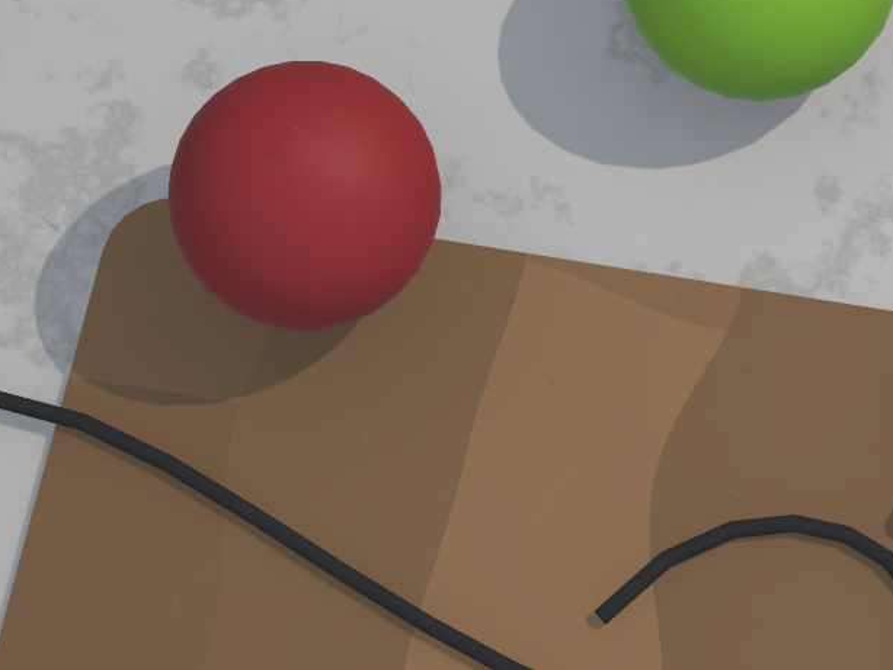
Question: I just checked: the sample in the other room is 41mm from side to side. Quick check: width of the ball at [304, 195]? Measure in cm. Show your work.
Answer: Depth ≈ 55.5 cm
Endpoints: (183, 256), (426, 135)
Apparent size = sqrt((426 - 183)^2 + (256 - 135)^2) = 271 px
Focal length ≈ 2710 px
Actual size = depth * apparent size / focal length = 55.5 * 271 / 2710 = 5.5 cm
